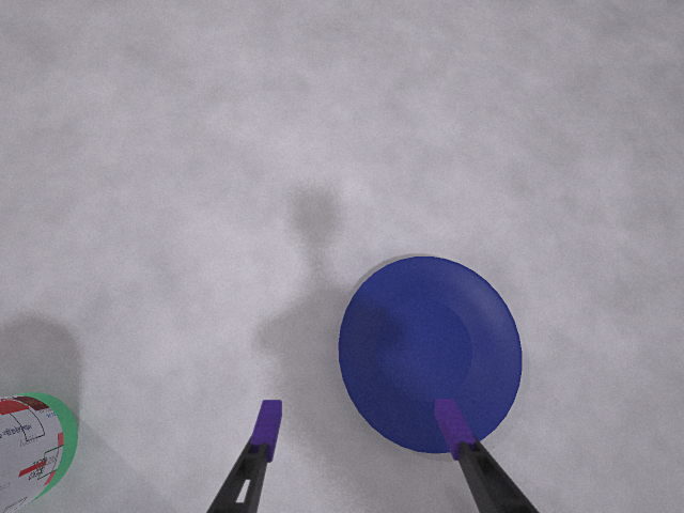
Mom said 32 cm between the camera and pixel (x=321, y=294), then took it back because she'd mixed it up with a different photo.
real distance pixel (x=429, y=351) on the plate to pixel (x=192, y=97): 30 cm
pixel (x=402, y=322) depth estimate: 28 cm
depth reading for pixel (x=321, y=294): 28 cm
